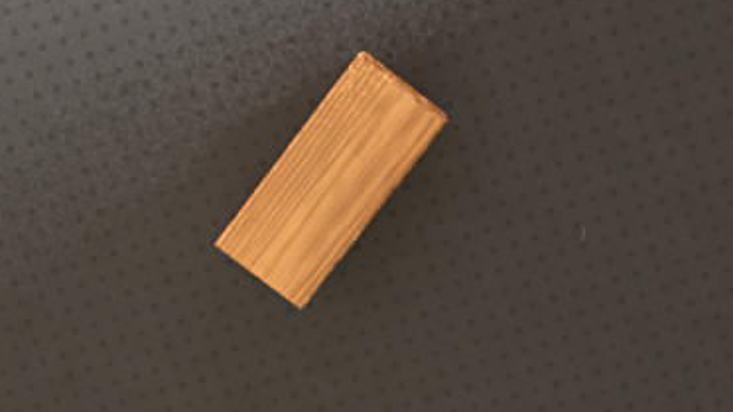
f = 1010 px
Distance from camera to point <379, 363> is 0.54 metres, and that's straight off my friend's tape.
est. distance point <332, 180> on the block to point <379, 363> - 0.12 metres.
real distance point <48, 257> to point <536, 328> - 0.26 metres.
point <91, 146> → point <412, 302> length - 0.19 metres.
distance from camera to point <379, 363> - 0.54 metres.
